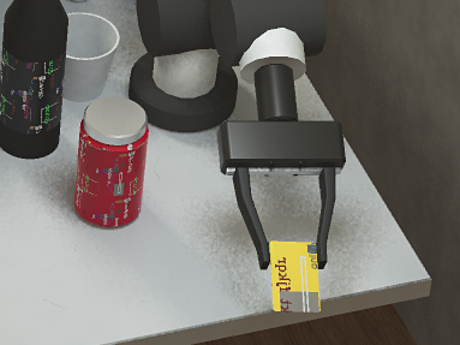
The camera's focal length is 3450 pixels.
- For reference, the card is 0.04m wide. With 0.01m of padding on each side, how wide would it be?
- 0.06m
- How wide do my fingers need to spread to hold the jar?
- ~0.06m
